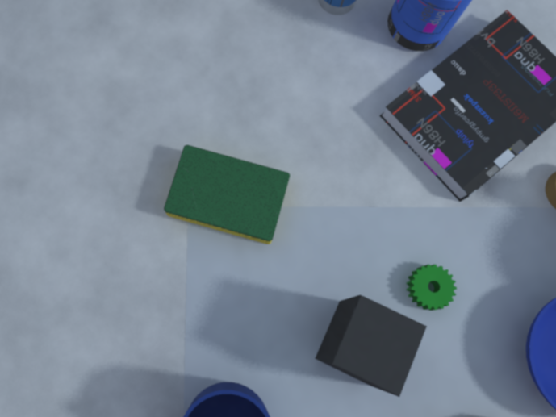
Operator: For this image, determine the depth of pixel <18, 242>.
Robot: It's roughly 52.9 centimeters from the lens.
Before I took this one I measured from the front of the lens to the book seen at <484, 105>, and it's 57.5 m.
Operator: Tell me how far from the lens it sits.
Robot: Roughly 57.5 centimeters. The 57.5 m figure must have the wrong number or unit.
